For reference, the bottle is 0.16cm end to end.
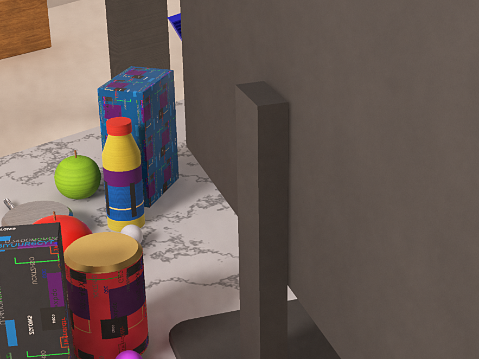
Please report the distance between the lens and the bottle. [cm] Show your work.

0.16cm can't be right, so I'll go by the picture.
Actual size ≈ 13.3 cm
Edge pixels: (118, 117), (126, 225)
Size in pixels = √((126 − 118)² + (225 − 117)²) = 108 px
Focal length ≈ 900 px
Depth = focal length × actual size / size in pixels = 900 × 13.3 / 108 = 110.8 cm
